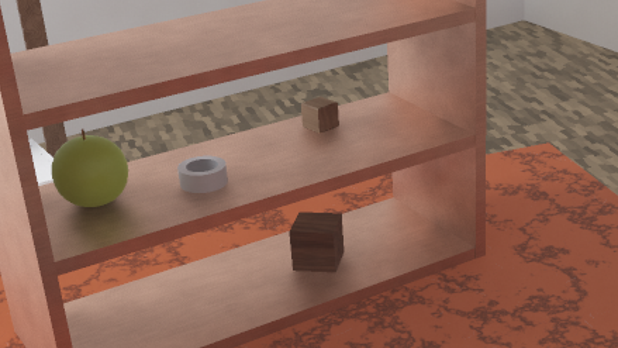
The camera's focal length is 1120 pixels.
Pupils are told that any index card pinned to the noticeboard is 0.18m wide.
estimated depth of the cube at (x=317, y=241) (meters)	1.23
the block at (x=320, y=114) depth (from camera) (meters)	1.22
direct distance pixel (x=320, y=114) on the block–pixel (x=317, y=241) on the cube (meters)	0.14
